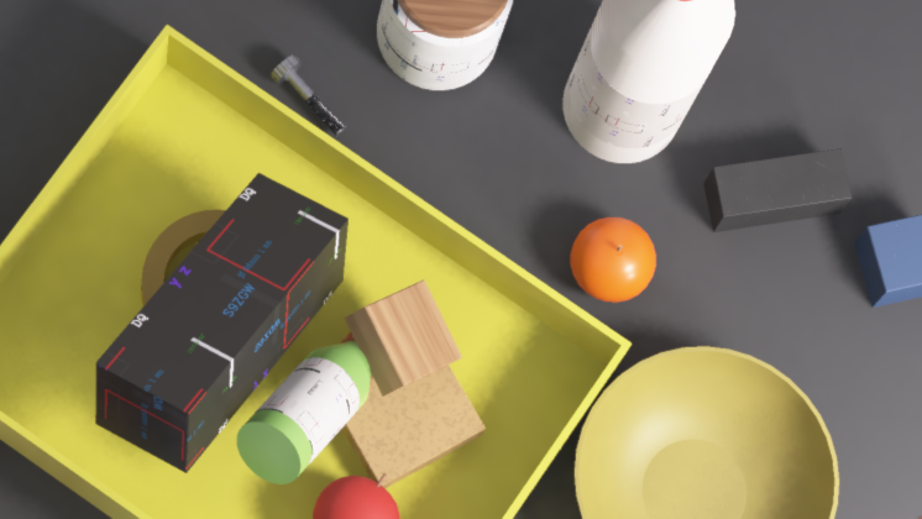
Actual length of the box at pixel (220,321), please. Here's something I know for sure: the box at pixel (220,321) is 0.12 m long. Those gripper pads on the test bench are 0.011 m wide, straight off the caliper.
0.12 m.
